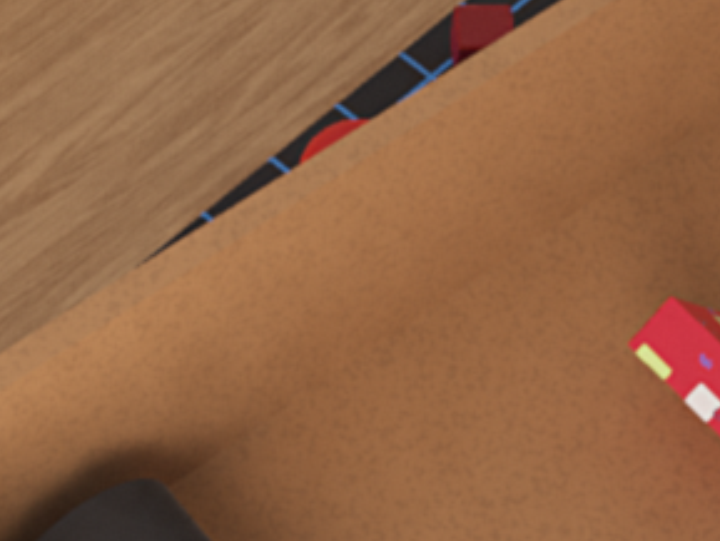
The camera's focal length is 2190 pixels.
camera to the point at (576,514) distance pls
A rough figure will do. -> Roughly 40 inches.
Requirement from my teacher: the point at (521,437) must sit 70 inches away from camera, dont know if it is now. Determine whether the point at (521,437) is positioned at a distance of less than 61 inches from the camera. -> Yes.
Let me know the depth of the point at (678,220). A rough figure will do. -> The point at (678,220) sits about 43 inches away.
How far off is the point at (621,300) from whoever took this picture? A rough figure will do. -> Looks like 42 inches.
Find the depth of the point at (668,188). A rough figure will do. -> 44 inches from the camera.
